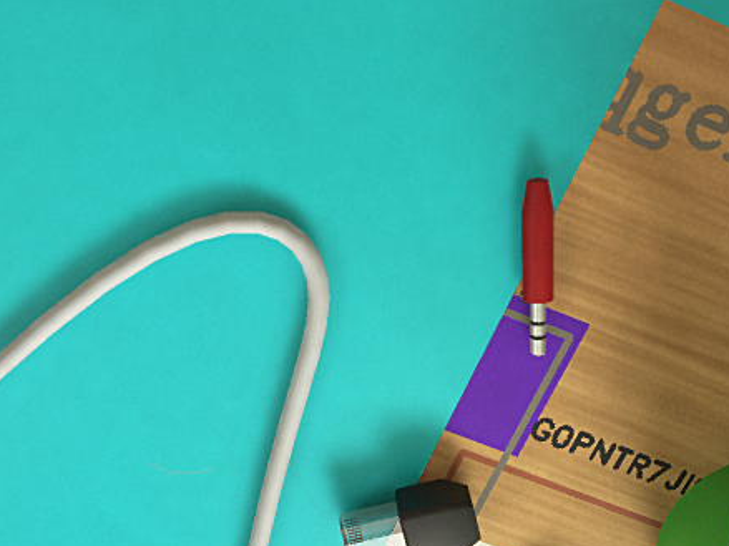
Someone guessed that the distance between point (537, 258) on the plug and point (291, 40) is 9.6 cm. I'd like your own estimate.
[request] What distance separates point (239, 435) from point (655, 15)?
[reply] ~13.6 cm
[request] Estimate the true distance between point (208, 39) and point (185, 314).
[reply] ~6.4 cm
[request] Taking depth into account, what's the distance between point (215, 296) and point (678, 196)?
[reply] ~10.9 cm
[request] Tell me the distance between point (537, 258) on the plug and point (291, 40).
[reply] ~7.3 cm
